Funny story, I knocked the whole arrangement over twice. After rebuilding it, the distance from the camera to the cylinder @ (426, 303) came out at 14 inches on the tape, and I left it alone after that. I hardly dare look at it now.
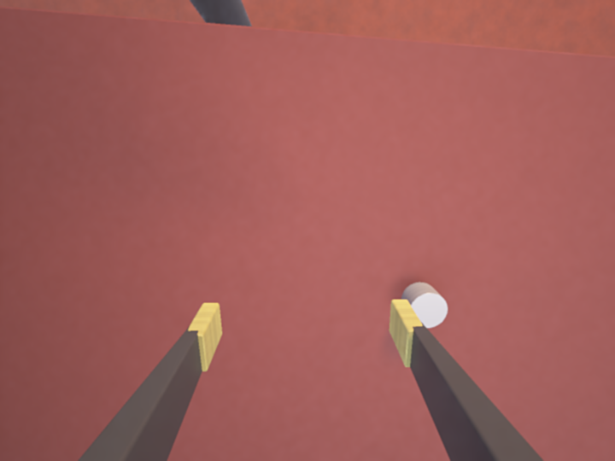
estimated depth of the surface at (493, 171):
14 inches
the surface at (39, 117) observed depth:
13.4 inches
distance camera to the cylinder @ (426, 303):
14 inches
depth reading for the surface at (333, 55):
12.9 inches
